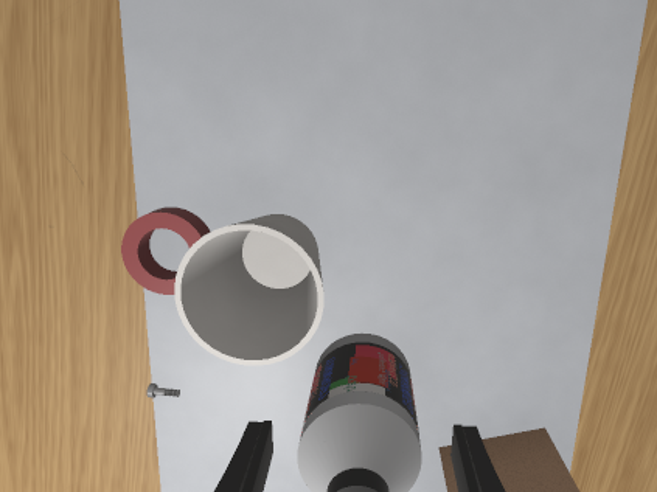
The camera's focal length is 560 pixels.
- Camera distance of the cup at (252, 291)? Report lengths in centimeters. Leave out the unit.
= 34.8
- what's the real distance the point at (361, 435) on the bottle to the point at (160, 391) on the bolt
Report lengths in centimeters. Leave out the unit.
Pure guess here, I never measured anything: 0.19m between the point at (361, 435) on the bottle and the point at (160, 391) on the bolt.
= 17.3
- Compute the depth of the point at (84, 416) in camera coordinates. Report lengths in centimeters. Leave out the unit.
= 40.1
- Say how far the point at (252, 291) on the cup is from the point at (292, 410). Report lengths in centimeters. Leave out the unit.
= 9.7
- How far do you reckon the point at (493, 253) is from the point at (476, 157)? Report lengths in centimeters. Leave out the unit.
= 6.2
